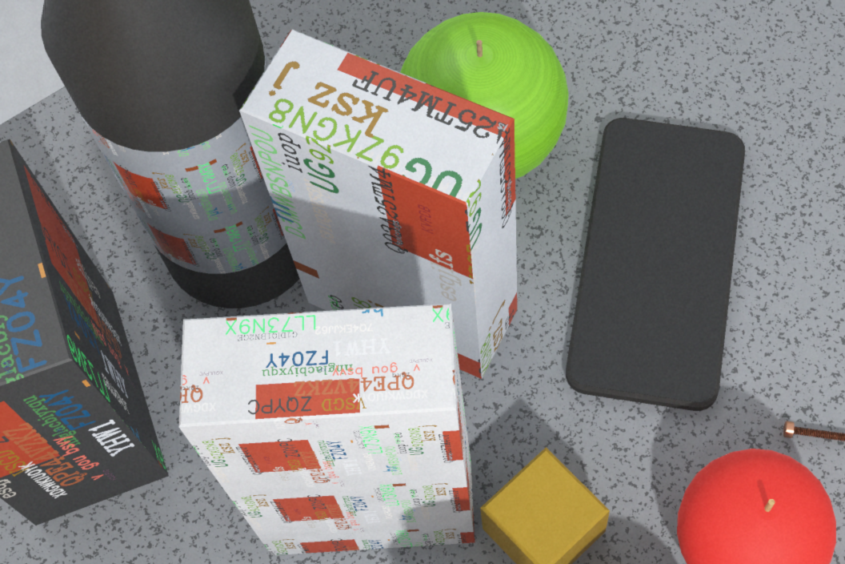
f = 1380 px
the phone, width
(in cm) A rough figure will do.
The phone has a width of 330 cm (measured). That 330 cm doesn't fit this picture. I'd estimate 7 cm.
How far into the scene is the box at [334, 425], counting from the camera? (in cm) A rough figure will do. about 46 cm
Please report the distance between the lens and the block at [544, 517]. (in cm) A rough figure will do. about 58 cm
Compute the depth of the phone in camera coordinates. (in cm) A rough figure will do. about 66 cm
